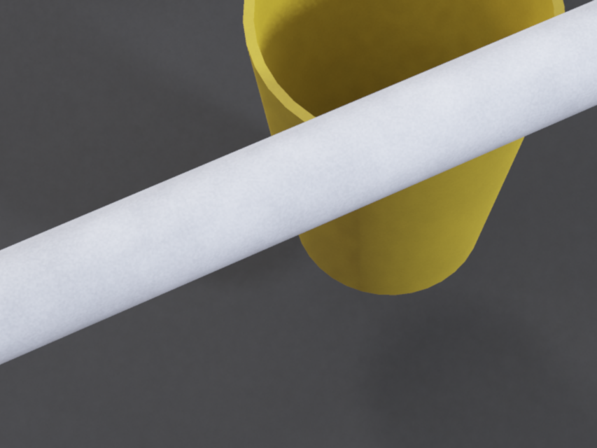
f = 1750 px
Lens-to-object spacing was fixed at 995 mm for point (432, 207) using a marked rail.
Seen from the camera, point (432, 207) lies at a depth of 995 mm.
